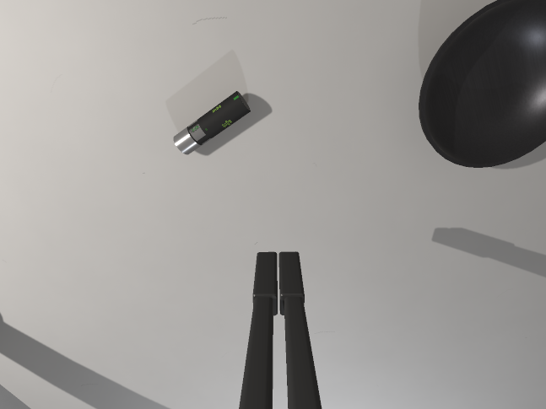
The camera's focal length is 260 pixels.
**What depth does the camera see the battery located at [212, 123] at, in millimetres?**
200 mm

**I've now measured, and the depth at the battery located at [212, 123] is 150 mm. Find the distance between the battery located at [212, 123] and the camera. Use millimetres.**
150 mm

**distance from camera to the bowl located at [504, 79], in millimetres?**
146 mm

